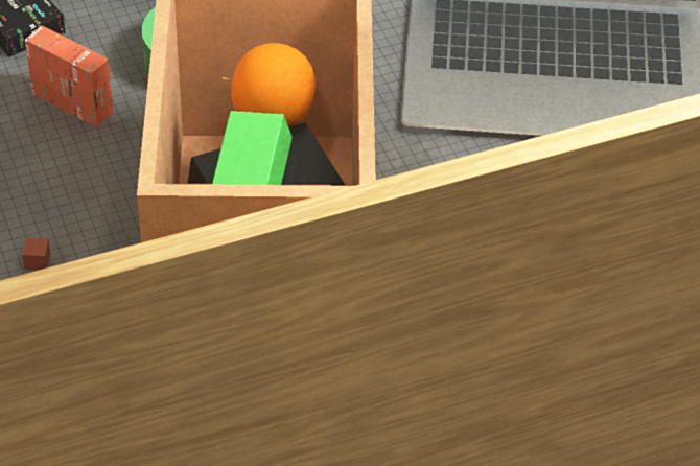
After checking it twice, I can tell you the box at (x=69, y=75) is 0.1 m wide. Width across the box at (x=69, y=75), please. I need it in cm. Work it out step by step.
Actual size ≈ 10.0 cm (your figure)
Answer: 10.0 cm
